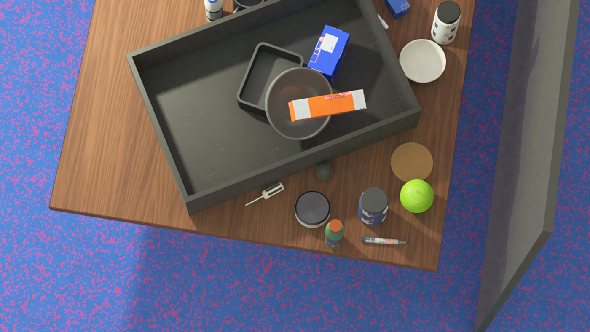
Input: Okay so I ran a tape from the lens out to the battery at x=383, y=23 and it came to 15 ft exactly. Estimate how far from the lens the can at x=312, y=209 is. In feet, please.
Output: approx. 14.3 ft
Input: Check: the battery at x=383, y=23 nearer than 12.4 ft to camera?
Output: no
